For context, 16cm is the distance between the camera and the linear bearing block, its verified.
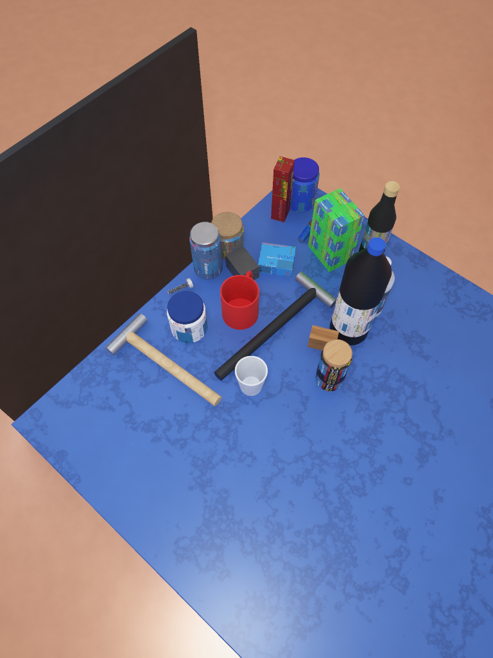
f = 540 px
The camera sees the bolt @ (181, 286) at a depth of 128cm.
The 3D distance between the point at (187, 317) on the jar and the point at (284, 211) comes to 41cm.
